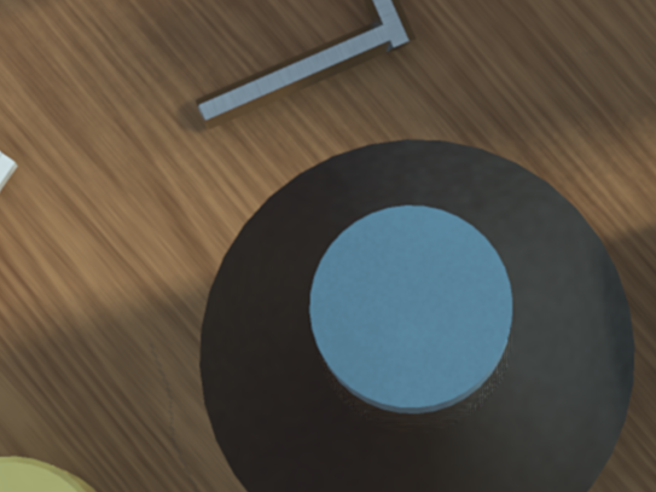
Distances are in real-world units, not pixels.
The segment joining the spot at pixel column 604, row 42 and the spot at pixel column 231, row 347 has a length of 9 inches.
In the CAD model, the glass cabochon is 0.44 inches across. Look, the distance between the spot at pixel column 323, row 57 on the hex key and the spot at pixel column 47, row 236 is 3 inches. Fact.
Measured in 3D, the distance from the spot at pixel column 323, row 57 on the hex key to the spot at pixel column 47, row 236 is 3 inches.
